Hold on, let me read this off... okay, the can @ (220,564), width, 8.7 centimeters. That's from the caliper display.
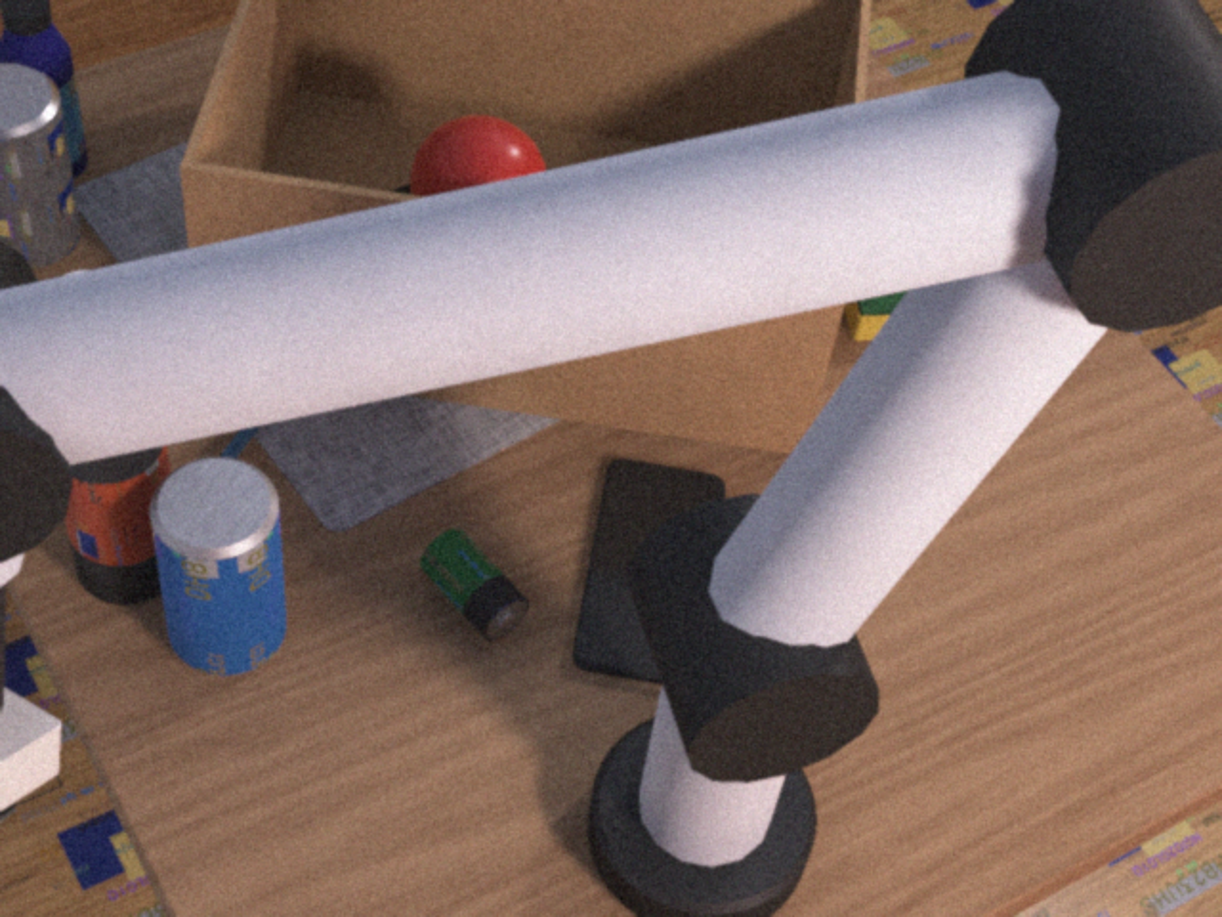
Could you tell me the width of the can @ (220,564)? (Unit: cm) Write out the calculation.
True span = 8.7 cm (given)
There's nothing to calculate: the width is 8.7 cm.
